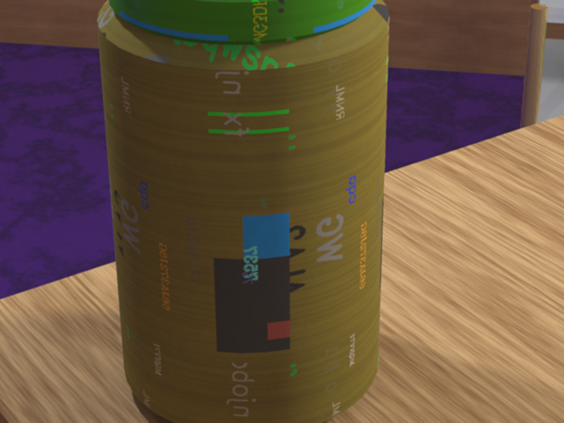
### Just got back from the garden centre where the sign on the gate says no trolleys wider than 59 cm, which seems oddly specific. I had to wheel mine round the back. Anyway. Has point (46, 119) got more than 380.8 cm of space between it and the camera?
No

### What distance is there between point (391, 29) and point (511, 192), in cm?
240 cm

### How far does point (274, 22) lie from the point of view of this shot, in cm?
37.2 cm

